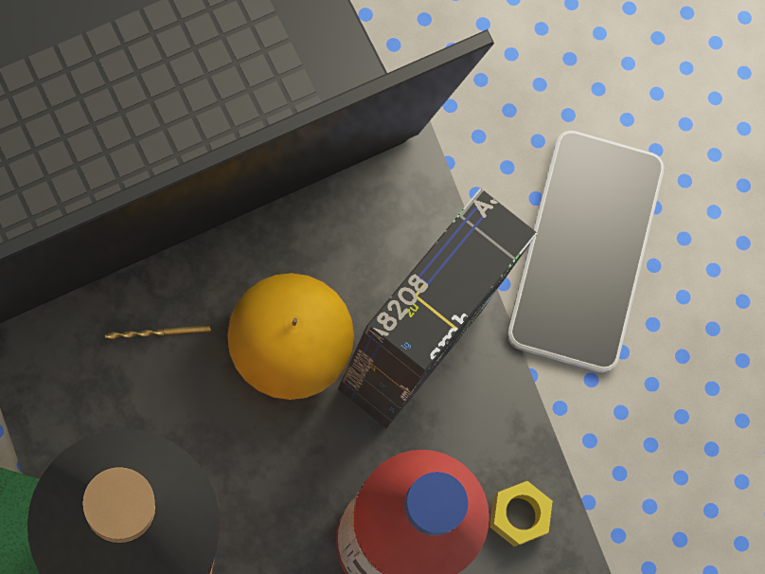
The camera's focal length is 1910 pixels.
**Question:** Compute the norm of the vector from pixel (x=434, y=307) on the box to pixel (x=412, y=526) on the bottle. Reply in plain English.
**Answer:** 110 mm

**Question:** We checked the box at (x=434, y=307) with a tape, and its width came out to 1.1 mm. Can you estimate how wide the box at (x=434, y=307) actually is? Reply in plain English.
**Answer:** 1.1 mm can't be right. It looks like about 40 mm.

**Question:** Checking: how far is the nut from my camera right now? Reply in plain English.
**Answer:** Somewhere near 1113 mm.

